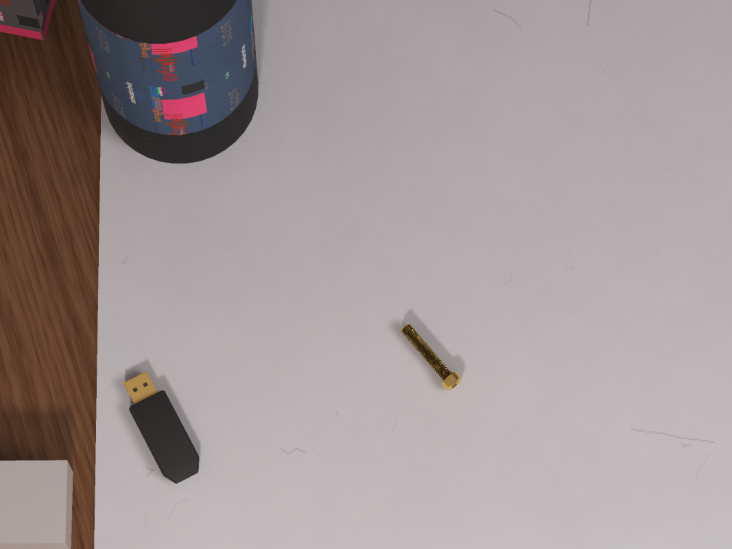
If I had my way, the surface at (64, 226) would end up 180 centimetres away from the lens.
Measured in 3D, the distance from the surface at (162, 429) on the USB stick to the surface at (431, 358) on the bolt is 13 centimetres.
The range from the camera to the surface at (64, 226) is 117.8 centimetres.
